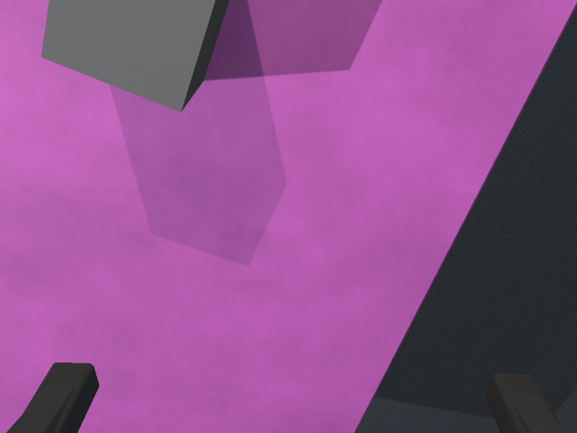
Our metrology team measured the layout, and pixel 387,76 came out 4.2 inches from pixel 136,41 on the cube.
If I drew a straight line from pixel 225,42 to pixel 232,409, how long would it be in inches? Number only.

9.4

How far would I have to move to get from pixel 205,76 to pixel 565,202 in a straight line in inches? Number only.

56.8

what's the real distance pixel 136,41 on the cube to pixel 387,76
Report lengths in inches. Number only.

4.2

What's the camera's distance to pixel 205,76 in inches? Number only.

7.8

